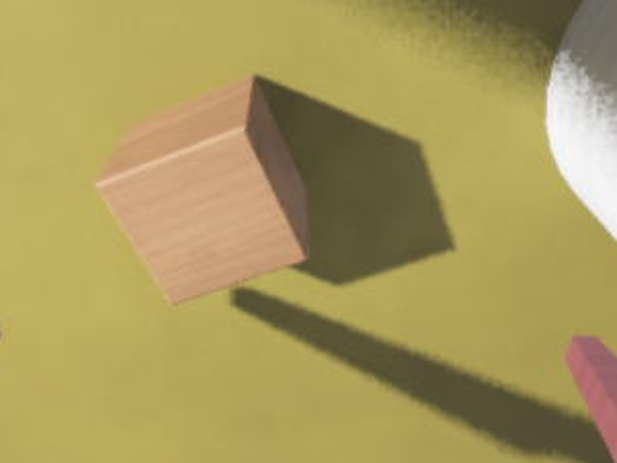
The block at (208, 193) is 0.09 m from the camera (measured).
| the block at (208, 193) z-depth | 0.09 m |
